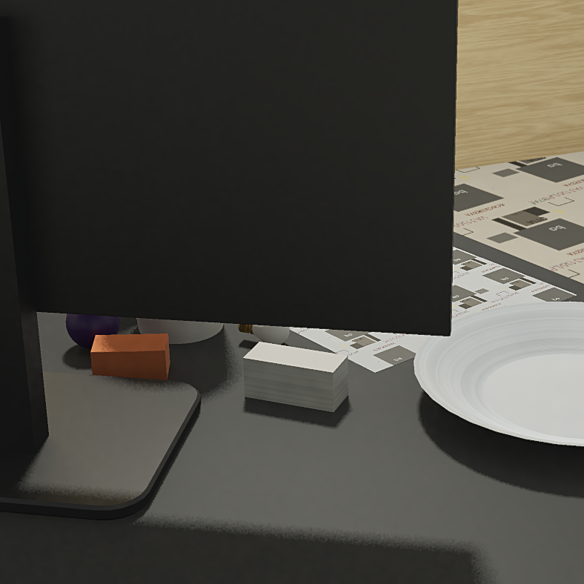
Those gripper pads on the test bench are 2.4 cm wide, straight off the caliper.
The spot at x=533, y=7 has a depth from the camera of 373 cm.
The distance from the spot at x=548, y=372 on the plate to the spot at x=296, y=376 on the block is 18 cm.
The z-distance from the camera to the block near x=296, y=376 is 99 cm.
